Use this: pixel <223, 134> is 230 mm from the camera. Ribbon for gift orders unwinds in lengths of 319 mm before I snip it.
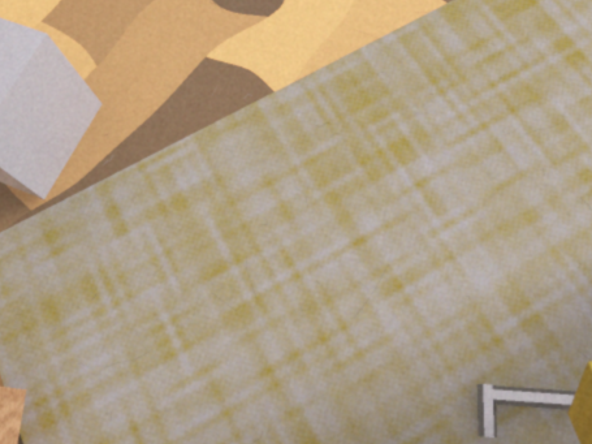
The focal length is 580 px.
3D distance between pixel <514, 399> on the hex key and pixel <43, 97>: 188 mm
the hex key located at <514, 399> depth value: 182 mm
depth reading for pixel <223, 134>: 230 mm
